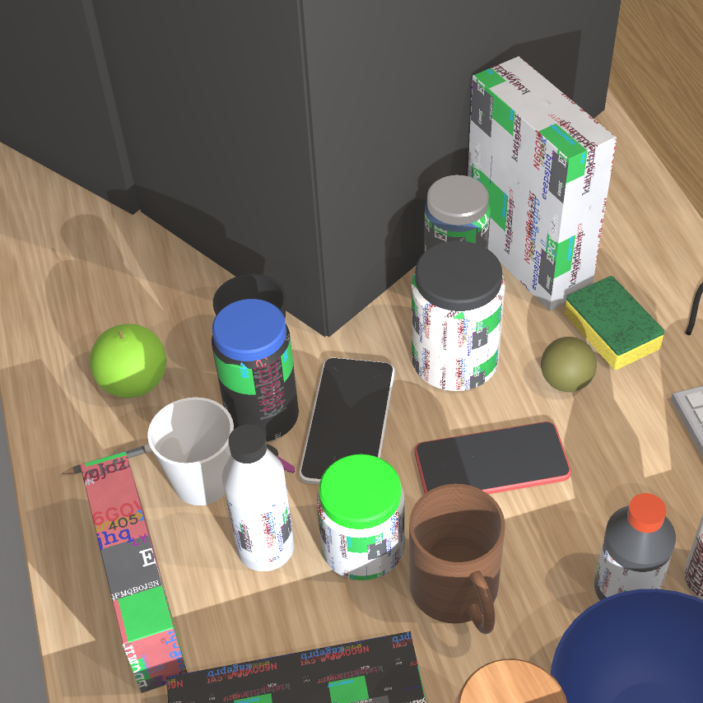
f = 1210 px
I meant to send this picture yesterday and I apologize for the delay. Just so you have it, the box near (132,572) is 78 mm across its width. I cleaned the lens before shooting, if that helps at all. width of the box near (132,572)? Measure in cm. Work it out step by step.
True span = 7.8 cm, as given
Answer: 7.8 cm
